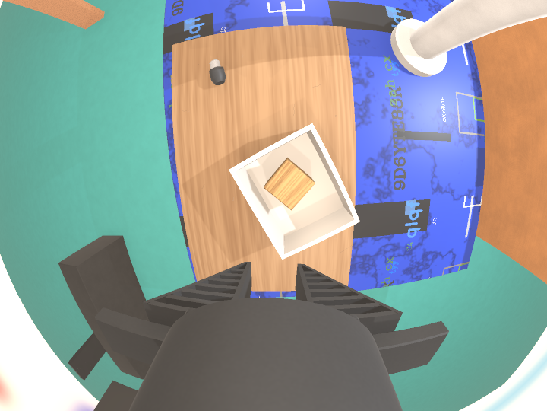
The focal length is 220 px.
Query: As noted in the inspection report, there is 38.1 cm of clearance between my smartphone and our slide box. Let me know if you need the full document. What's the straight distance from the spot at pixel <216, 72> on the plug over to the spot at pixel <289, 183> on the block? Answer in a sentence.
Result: It's about 16.7 cm.
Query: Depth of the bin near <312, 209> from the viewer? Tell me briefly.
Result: About 29.5 cm from the camera.
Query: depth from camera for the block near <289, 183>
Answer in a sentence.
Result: Its depth is about 24.6 cm.
